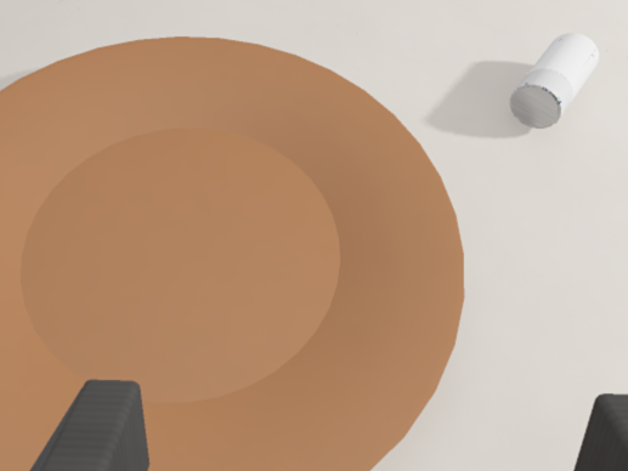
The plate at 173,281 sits 240 mm from the camera.
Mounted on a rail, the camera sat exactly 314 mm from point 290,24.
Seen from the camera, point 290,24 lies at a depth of 314 mm.
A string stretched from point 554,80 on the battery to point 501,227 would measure 75 mm.
